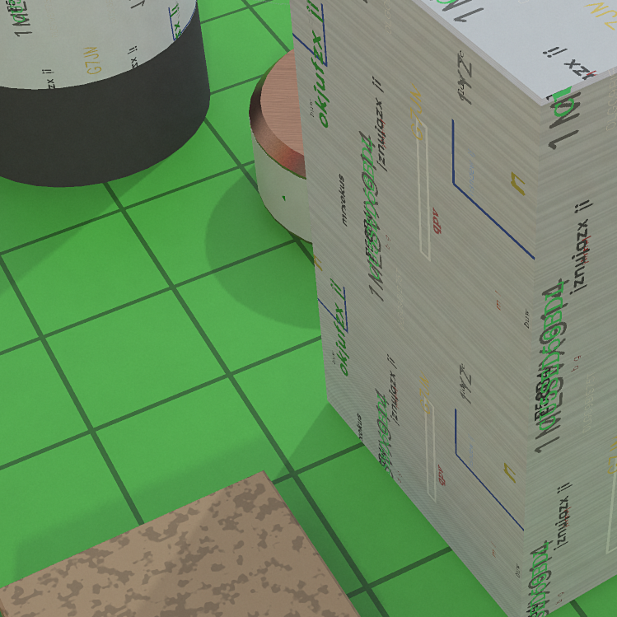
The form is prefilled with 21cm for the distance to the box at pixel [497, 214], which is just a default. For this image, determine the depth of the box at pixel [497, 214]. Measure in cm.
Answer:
29.5cm.
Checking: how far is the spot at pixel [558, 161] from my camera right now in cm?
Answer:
27.5cm.
